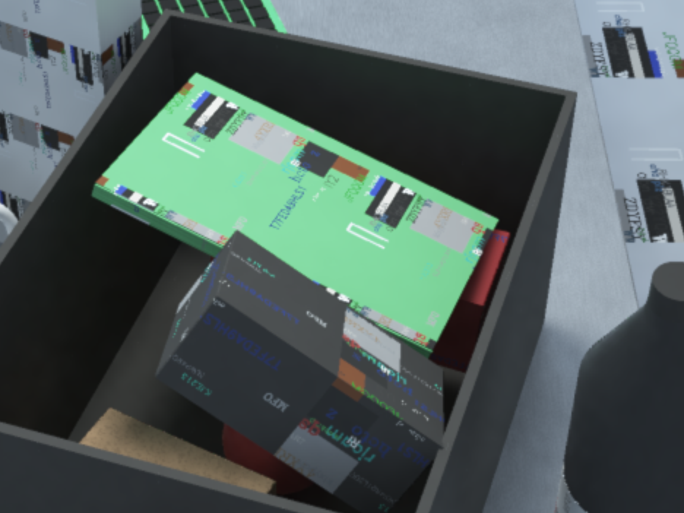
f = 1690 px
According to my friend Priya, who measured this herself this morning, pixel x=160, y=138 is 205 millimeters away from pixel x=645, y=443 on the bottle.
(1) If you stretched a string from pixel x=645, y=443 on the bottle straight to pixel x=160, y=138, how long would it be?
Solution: I get 205 millimeters.
